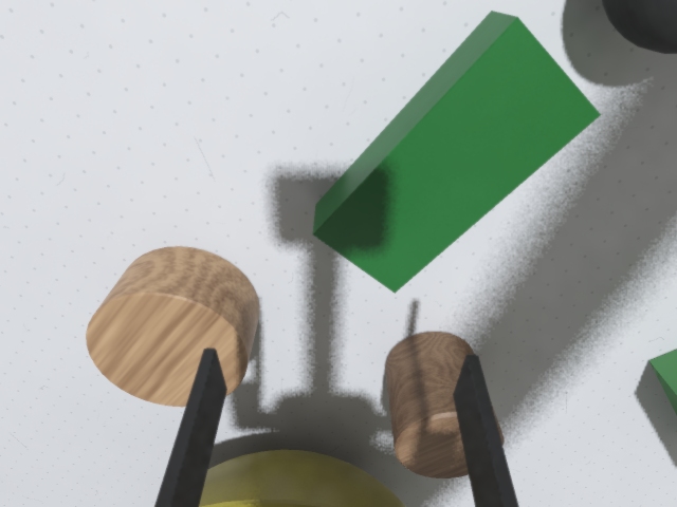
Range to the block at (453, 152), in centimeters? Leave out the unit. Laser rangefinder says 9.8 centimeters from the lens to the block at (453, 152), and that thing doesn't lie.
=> 9.8
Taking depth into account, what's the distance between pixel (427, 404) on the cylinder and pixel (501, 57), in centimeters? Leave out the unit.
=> 9.2
